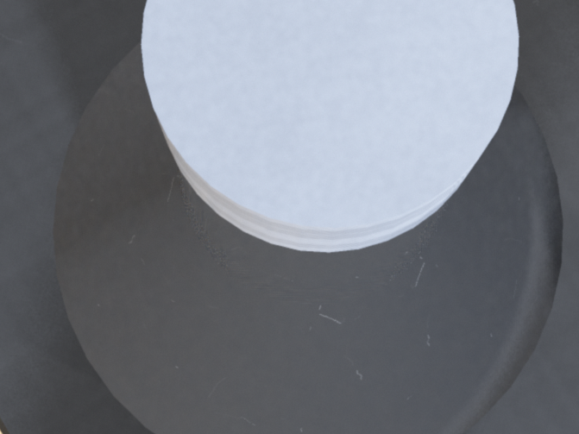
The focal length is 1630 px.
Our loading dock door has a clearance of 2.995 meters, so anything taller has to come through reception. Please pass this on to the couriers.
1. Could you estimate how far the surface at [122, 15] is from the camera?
It's about 0.438 meters away.
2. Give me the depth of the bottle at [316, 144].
I'd say 0.128 meters.
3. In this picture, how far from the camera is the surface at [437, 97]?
It's roughly 0.129 meters from the lens.
